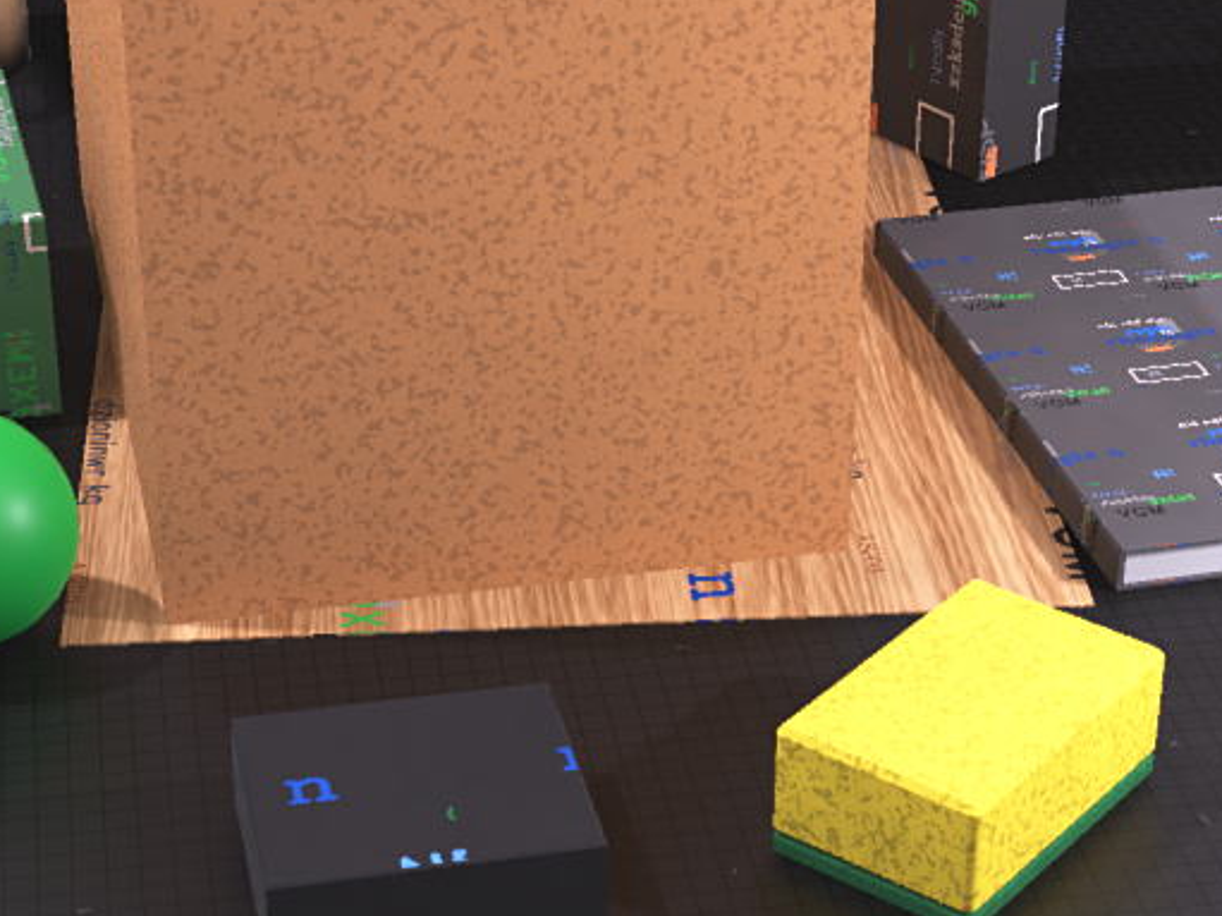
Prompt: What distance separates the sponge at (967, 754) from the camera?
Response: Around 80.8cm.

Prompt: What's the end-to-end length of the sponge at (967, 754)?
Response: It comes to about 10cm.

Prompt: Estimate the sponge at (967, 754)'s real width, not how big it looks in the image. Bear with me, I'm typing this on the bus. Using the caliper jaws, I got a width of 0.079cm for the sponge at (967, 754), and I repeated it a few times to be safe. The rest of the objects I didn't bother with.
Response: I think there's been a mix-up: it looks like 7cm, not 0.079cm.

